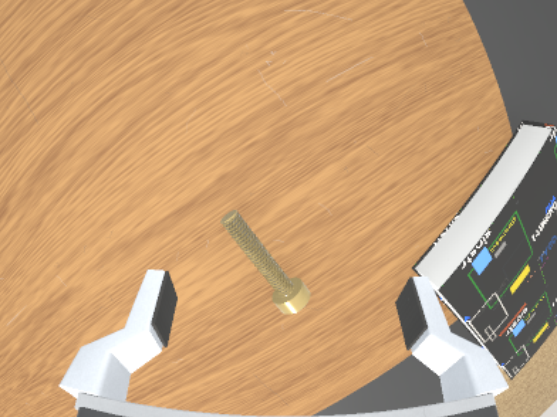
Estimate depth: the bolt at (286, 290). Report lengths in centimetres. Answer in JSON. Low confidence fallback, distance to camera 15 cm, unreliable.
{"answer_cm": 15.7}

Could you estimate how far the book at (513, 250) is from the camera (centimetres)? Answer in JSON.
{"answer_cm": 16.6}

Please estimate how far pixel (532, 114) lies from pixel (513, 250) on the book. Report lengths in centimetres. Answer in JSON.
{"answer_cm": 10.7}

